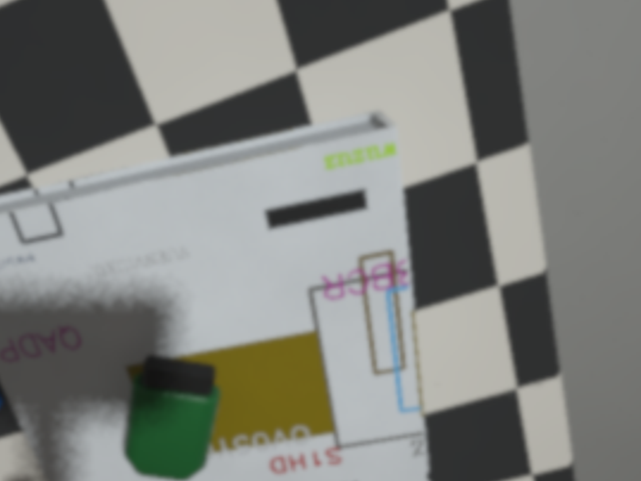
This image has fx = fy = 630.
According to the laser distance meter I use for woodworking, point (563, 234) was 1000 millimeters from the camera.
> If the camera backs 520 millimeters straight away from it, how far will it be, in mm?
1520 millimeters.
